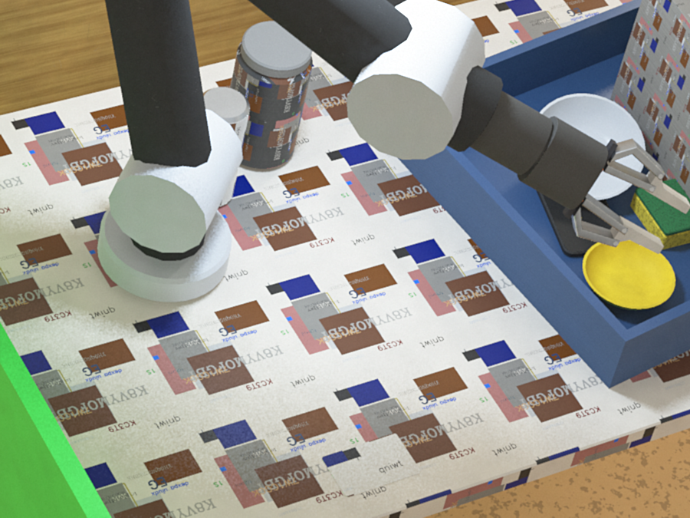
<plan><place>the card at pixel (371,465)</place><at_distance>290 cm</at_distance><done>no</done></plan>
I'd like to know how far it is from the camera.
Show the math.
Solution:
True size ≈ 8.3 cm
Endpoints: (333, 477), (408, 452)
Size in pixels = sqrt((408 - 333)^2 + (477 - 452)^2) = 79 px
Focal length ≈ 2910 px
Depth = focal length * true size / size in pixels = 2910 * 8.3 / 79 = 305.7 cm
